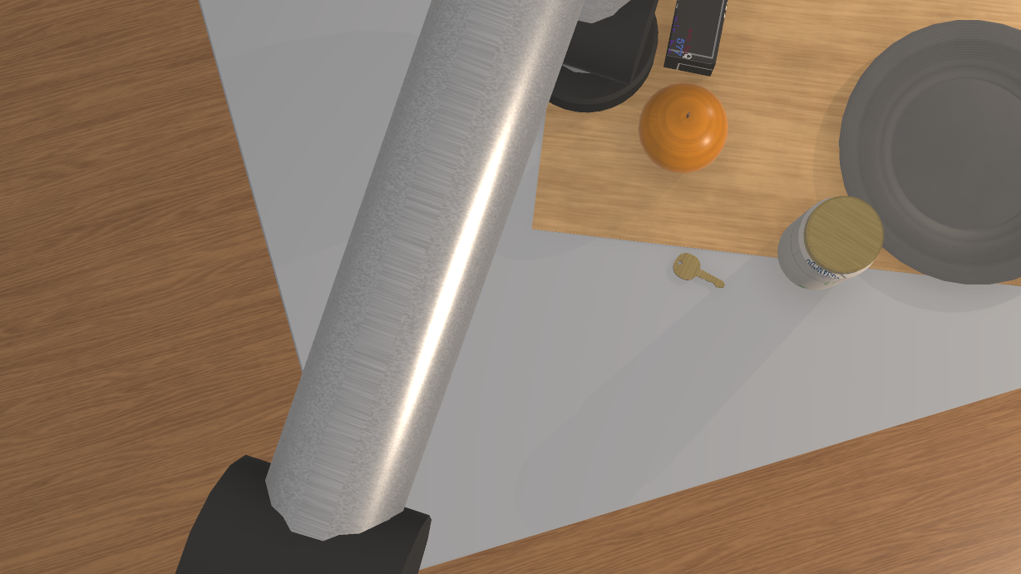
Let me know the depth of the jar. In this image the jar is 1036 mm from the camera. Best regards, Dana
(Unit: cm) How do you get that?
Distance = 103.6 cm (given)
Answer: 103.6 cm
